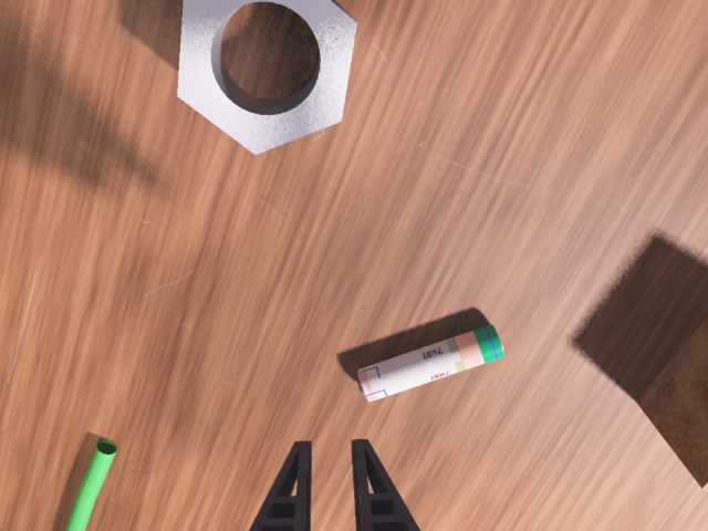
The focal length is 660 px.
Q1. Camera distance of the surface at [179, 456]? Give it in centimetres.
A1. approximately 22 centimeters

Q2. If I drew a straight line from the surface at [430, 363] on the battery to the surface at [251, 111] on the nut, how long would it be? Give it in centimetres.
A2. approximately 9.2 centimeters

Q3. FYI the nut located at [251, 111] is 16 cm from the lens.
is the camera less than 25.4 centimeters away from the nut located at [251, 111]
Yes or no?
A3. yes

